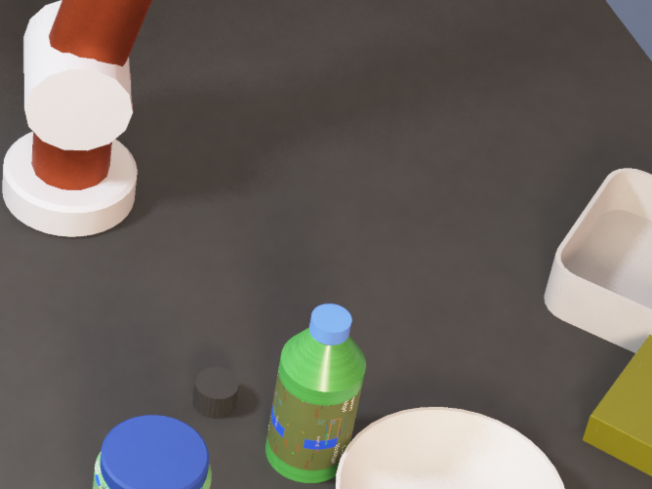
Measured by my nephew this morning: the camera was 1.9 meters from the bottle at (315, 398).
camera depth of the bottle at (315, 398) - 1.9 meters.
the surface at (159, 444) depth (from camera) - 1.8 meters.
